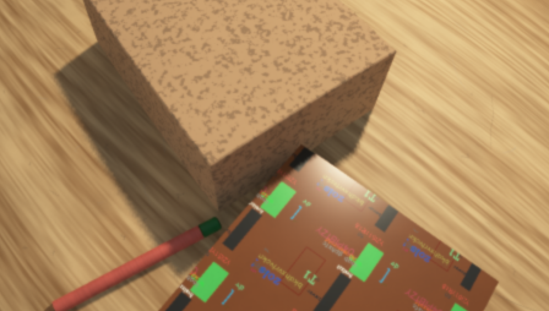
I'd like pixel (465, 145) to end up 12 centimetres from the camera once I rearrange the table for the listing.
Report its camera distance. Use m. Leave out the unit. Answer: 0.325
